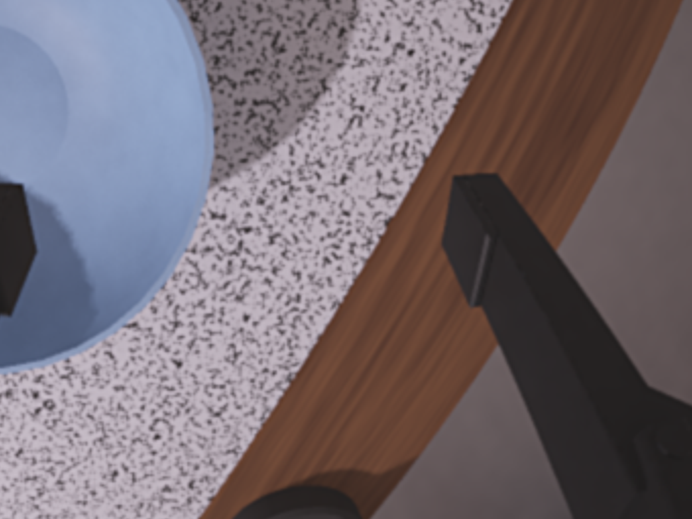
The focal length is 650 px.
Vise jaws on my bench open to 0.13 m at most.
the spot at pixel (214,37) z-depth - 0.259 m
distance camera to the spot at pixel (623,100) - 0.342 m
